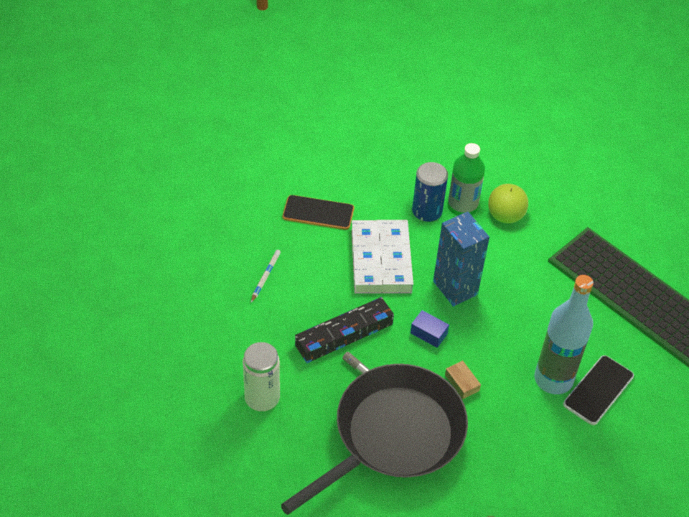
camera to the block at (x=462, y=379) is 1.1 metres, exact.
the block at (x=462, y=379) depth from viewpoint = 1.1 metres
